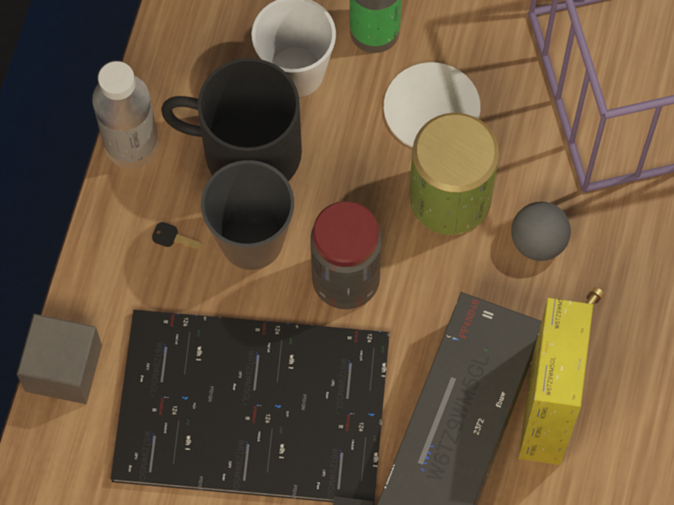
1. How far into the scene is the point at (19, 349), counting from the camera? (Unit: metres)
2.6 m
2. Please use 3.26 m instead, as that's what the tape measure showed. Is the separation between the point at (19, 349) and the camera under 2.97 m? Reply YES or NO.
NO
